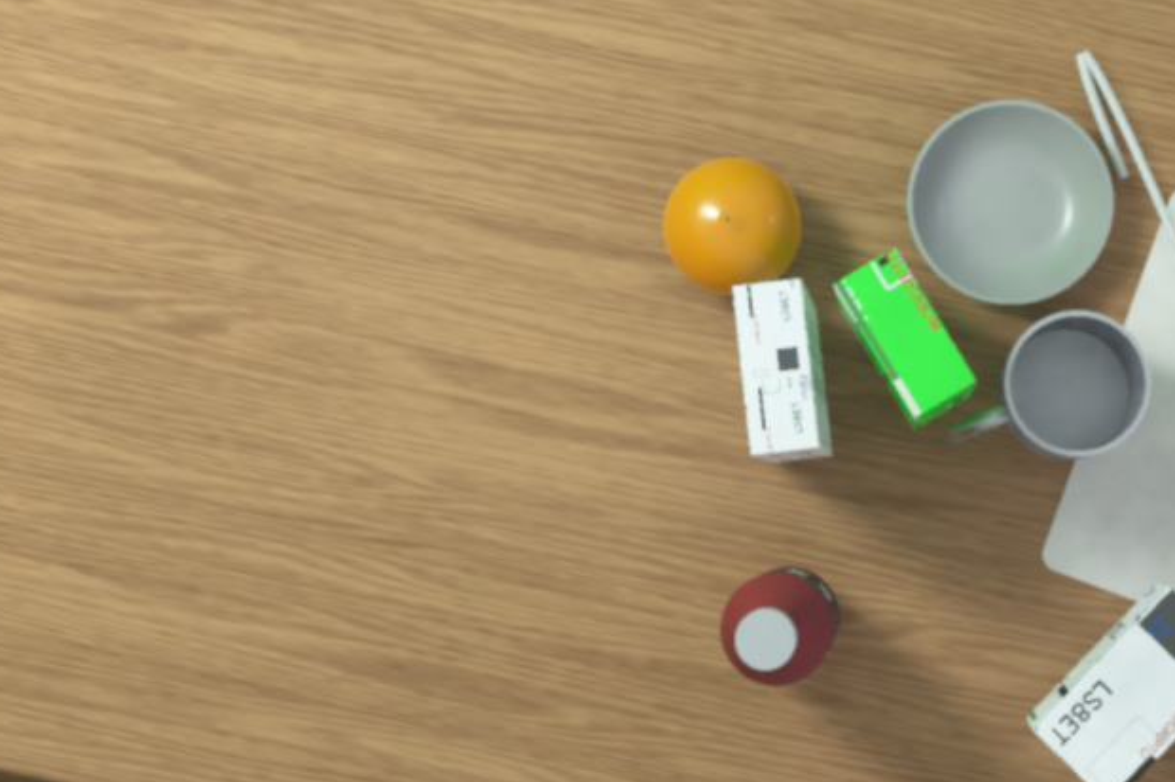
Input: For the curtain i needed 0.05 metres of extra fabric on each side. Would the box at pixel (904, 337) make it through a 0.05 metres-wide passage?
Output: Yes.
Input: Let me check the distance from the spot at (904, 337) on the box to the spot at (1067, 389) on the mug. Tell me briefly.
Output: 0.2 metres or so.
